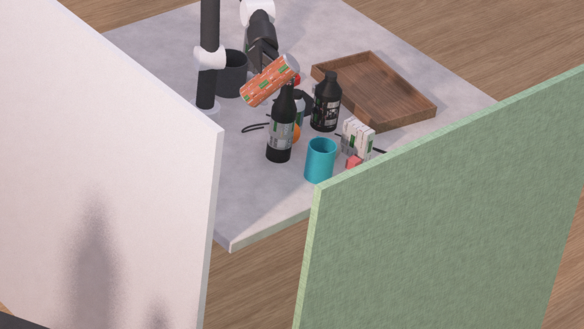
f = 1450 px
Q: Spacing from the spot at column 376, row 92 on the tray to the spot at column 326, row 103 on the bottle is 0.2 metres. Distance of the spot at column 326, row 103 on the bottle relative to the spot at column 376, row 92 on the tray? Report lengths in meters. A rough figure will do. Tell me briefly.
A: I get 0.2 metres.
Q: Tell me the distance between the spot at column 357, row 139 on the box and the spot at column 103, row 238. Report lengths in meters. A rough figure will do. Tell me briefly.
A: Straight line: 0.5 metres.
